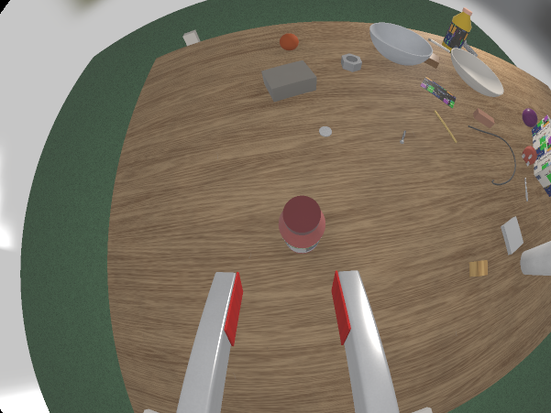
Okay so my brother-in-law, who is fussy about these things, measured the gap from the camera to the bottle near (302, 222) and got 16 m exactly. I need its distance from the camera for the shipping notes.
About 16.4 centimeters, going by the photo. Is 16 m a typo?

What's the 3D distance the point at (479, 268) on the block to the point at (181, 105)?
60.4 centimeters.

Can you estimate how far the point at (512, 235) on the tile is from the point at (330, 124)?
39.9 centimeters.

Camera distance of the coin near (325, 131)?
31.7 centimeters.

